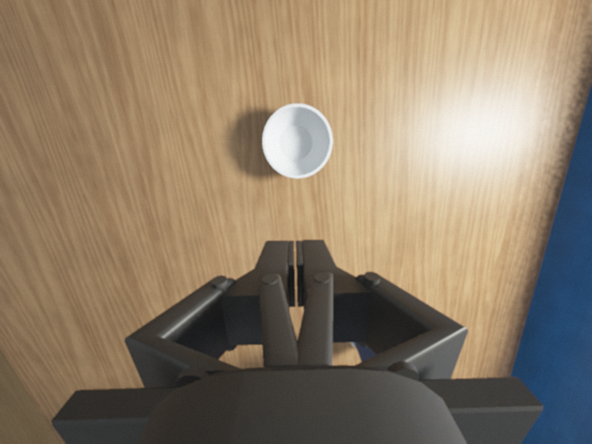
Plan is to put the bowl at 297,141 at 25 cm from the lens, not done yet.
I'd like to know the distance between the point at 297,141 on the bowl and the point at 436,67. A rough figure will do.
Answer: 21 cm.
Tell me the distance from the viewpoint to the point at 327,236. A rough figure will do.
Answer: 38 cm.
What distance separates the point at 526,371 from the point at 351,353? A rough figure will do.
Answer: 46 cm.
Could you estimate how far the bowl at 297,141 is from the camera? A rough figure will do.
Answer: 32 cm.
